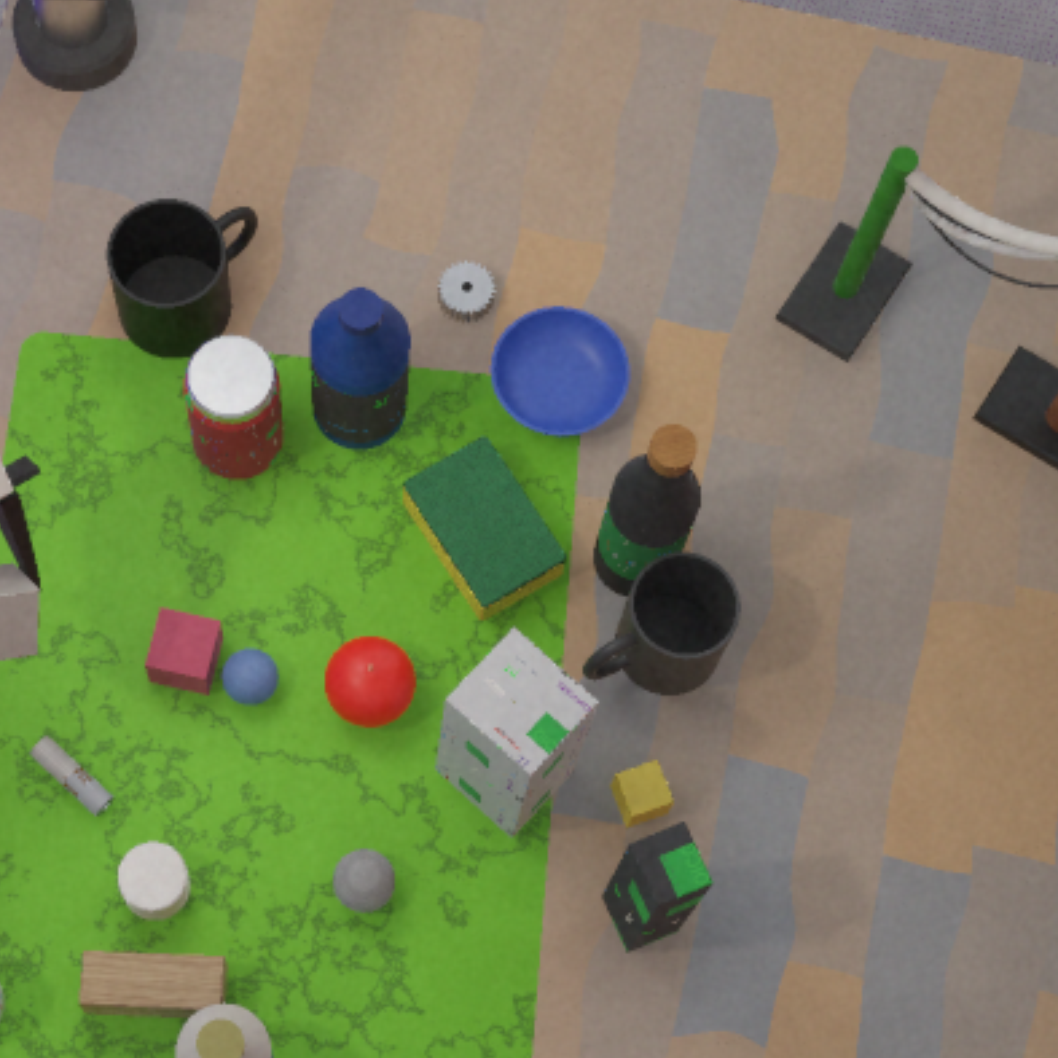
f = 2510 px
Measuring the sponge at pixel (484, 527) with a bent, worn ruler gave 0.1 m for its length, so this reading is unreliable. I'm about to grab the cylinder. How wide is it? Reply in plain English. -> The width across the cylinder works out to 0.05 m.
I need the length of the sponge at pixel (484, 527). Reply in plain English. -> Along its longest axis, the sponge at pixel (484, 527) measures 0.11 m.
